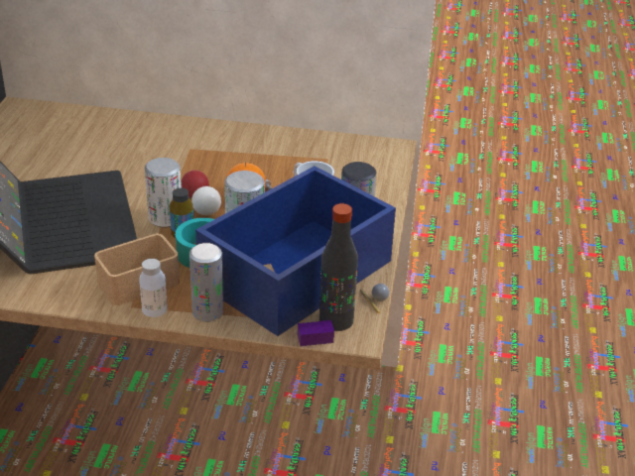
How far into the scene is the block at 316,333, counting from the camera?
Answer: ~170 centimetres
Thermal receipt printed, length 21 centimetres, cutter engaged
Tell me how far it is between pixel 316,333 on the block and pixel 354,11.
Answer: ~76 centimetres
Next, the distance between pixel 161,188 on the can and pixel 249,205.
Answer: ~19 centimetres
